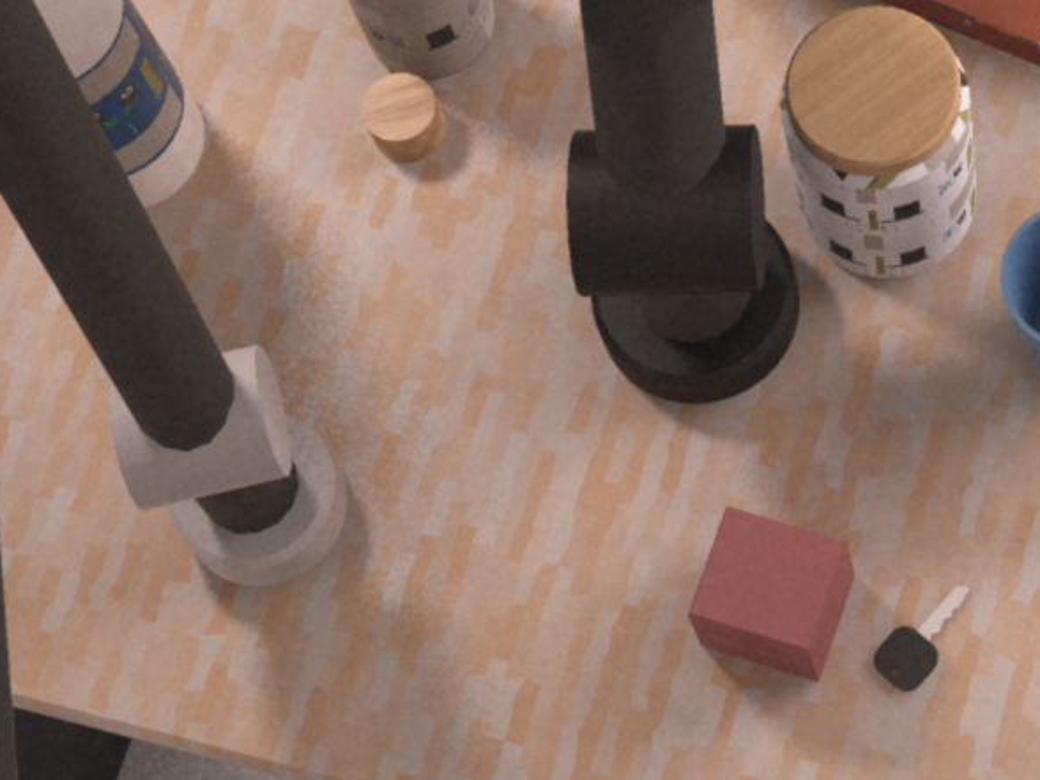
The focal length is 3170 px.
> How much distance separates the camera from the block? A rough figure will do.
about 5 ft
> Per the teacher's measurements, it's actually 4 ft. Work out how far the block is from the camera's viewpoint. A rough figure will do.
4 ft
